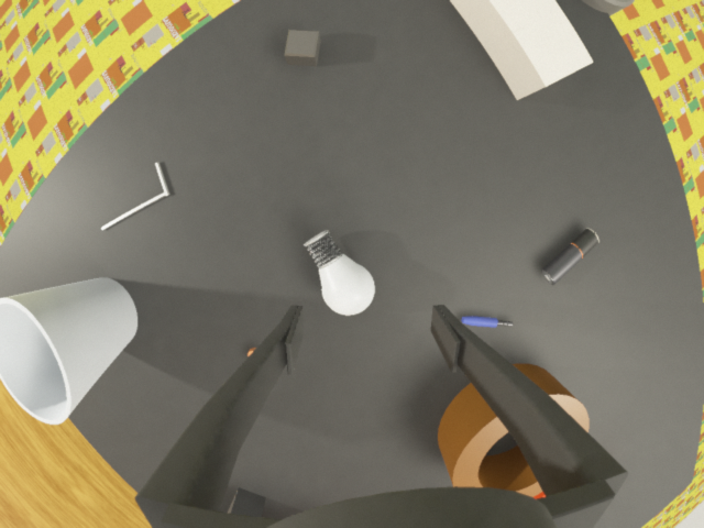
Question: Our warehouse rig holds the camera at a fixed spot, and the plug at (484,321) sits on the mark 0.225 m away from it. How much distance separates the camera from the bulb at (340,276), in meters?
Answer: 0.194 m

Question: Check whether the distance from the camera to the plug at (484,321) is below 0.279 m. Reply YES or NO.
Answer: YES

